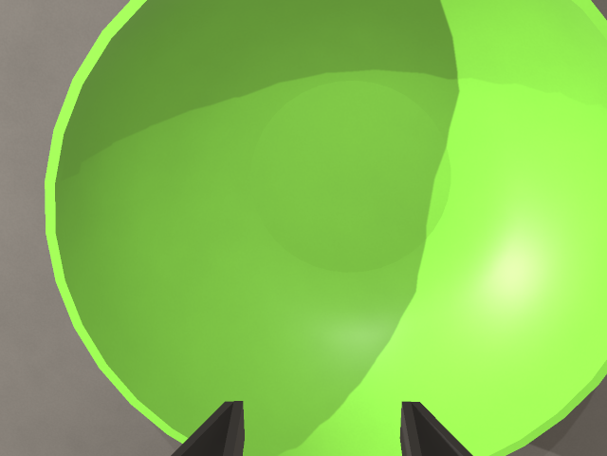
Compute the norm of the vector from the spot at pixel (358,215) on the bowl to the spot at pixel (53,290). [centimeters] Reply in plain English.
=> Around 12.6 cm.
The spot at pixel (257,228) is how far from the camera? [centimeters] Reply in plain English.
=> About 28.8 cm from the camera.
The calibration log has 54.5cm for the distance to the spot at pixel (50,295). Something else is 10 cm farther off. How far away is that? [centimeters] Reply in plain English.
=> That comes to 64.5 cm.
